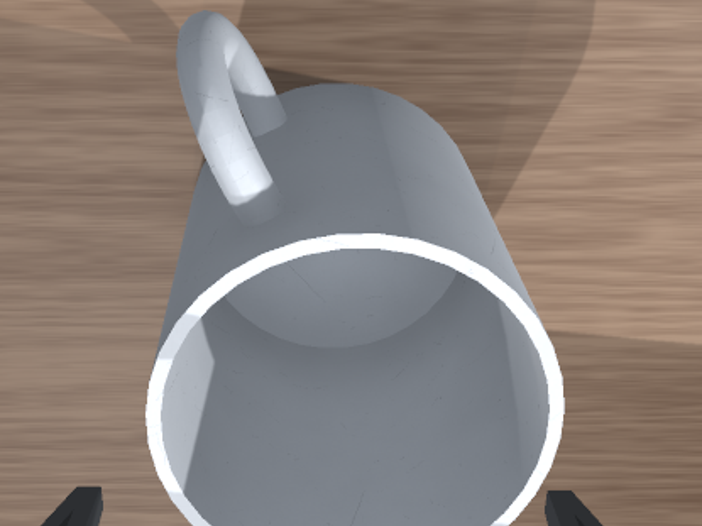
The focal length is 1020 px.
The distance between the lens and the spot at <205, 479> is 9 in.
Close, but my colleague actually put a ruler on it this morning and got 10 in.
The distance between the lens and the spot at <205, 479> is 10 in.
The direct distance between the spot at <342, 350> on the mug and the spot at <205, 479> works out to 4 in.
